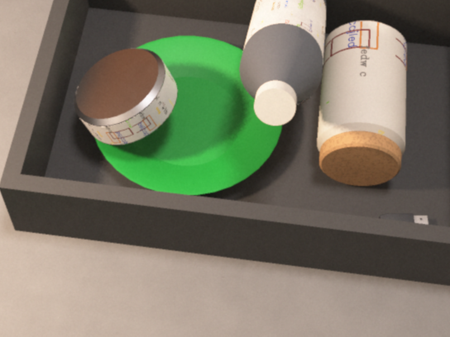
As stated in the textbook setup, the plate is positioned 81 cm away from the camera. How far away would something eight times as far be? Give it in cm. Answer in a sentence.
It works out to 648 cm.
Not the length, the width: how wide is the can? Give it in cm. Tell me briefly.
8.3 cm wide.
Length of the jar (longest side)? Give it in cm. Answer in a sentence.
It's 14.5 cm long.
